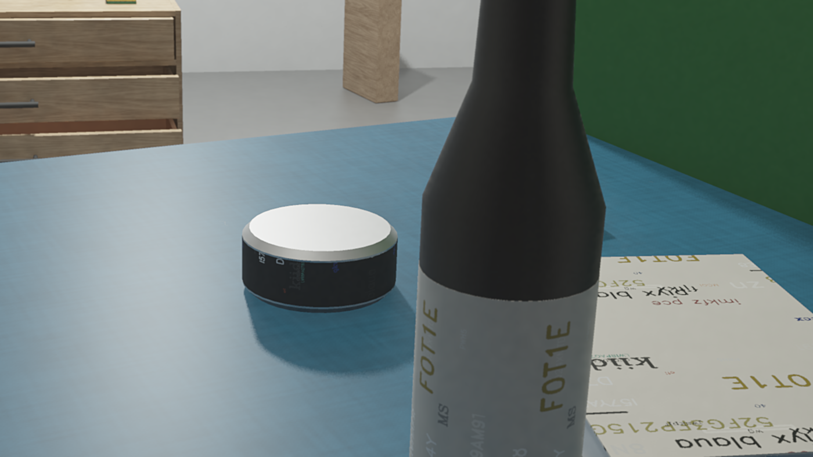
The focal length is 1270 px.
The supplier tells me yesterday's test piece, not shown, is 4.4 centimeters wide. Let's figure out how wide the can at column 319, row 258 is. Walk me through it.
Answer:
Depth ≈ 67.9 cm
Opposite edges: (242, 258), (396, 258)
Size in the image = 396 − 242 = 154 px
Actual size = depth × size in the image ÷ focal length = 67.9 × 154 ÷ 1270 = 8.2 cm
